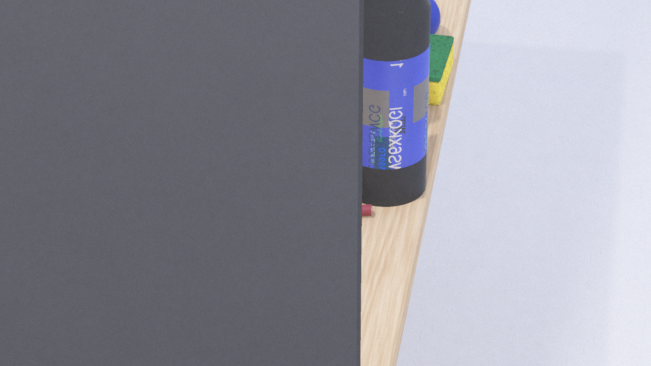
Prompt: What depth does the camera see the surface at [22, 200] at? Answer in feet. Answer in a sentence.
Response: I'd estimate 4.2 feet.

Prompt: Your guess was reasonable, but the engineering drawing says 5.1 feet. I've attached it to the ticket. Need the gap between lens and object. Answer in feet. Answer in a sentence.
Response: The stated value is 5.1 feet.

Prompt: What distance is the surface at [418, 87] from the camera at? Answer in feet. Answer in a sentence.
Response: The camera is 7.2 feet from the surface at [418, 87].

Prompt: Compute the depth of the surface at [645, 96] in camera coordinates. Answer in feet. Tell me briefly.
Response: 12.9 feet from the camera.

